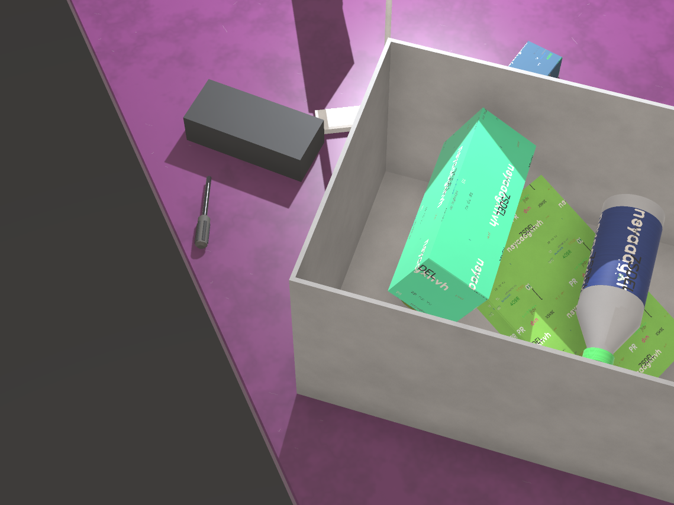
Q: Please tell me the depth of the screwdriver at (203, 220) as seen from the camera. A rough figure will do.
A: 1.46 metres
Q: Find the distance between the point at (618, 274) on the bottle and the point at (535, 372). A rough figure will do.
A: 0.17 metres
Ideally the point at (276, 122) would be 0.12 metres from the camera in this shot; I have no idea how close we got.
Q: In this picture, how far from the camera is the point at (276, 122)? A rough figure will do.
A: 1.5 metres
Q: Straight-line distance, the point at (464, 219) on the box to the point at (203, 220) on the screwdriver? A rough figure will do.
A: 0.35 metres
